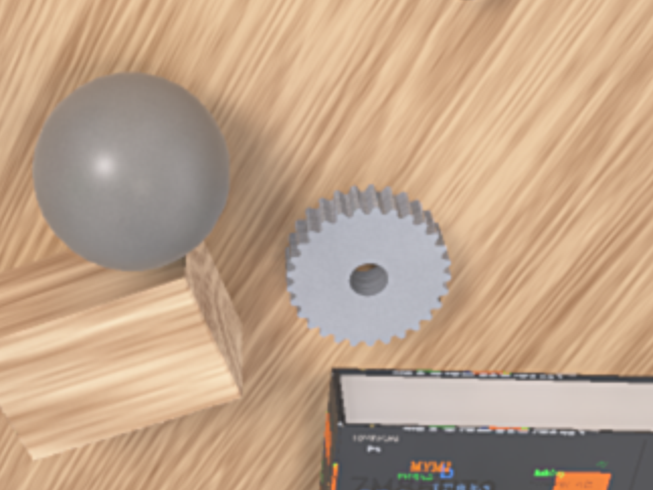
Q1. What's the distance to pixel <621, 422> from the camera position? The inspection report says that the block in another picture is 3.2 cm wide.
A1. Approximately 31.3 cm.

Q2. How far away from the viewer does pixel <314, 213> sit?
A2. Somewhere near 29.1 cm.

